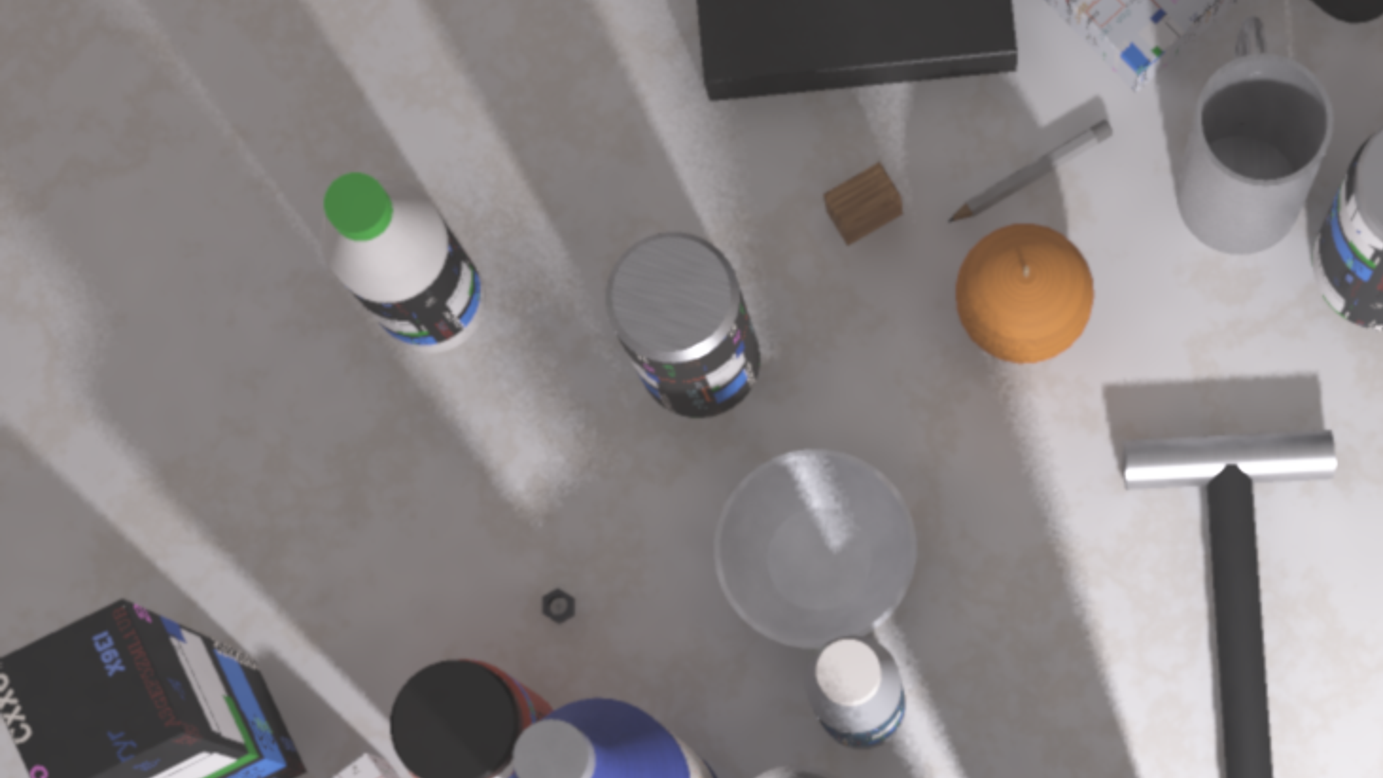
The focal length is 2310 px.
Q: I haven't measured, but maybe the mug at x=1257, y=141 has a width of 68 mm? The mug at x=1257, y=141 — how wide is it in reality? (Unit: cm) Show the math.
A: Distance ≈ 122.2 cm
Edge pixels: (1195, 116), (1317, 168)
Span in pixels = √((1317 - 1195)² + (168 - 116)²) = 133 px
Physical span = distance · span in pixels / focal length = 122.2 · 133 / 2310 = 7.0 cm
